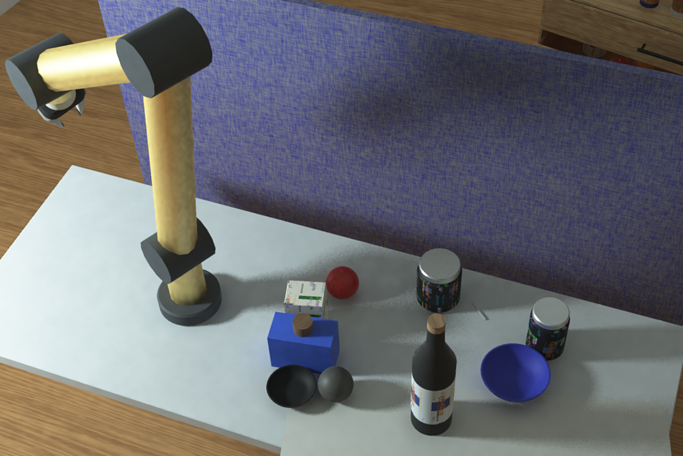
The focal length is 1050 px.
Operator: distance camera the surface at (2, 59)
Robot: 4.11 metres.
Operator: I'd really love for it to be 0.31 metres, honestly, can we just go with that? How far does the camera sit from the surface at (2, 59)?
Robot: 4.11 metres.
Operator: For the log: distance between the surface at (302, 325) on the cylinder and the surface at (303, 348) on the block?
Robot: 0.05 metres.
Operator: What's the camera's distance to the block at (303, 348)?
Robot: 1.95 metres.
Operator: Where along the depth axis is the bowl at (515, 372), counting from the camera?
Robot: 1.99 metres.
